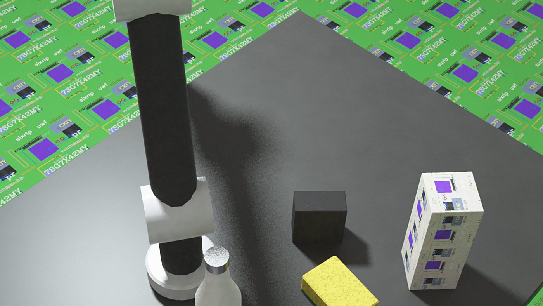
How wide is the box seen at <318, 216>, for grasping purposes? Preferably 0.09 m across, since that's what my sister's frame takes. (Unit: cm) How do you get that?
Distance ≈ 120.8 cm
Endpoints: (291, 216), (346, 216)
Size in the image = 346 − 291 = 55 px
Focal length ≈ 790 px
Physical size = distance × size in the image / focal length = 120.8 × 55 / 790 = 8.4 cm
